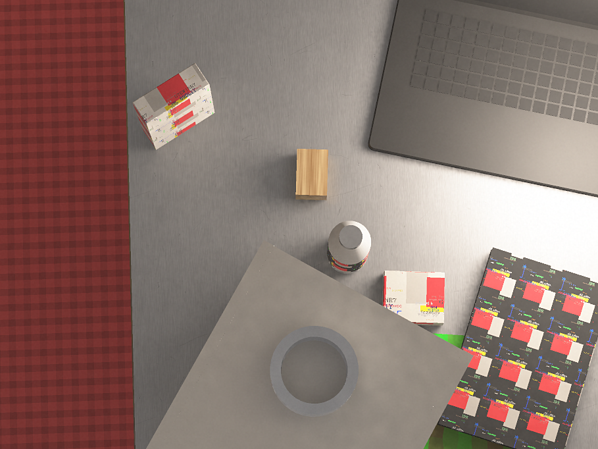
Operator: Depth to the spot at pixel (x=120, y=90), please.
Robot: 3.36 m
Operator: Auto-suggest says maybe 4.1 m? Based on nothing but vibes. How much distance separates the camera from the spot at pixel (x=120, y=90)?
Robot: 3.36 m
